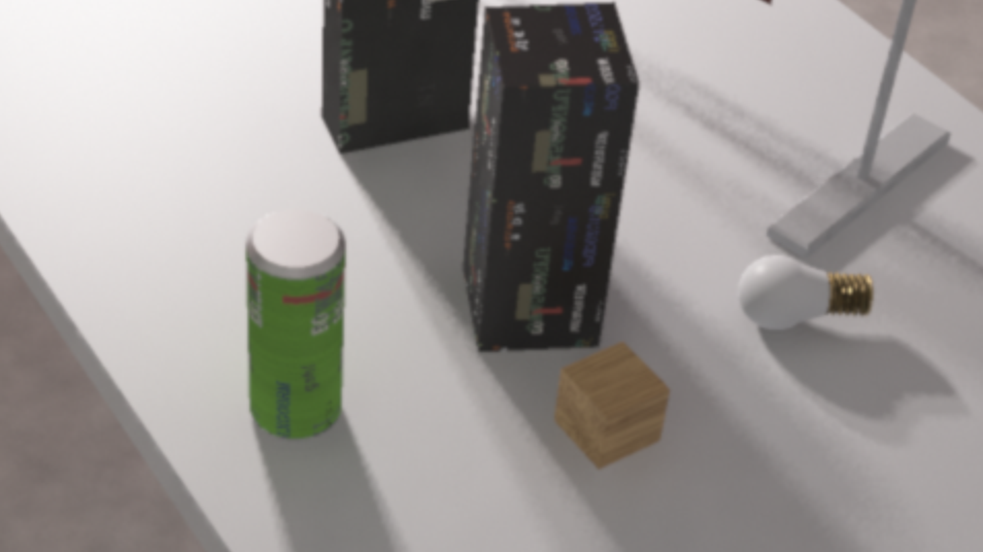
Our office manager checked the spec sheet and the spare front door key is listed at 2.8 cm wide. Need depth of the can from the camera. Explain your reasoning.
Real span ≈ 5.1 cm
Edges: (248, 324), (343, 324)
Apparent span = 343 − 248 = 95 px
Focal length ≈ 1980 px
Distance from the camera = focal length × real span / apparent span = 1980 × 5.1 / 95 = 106.3 cm
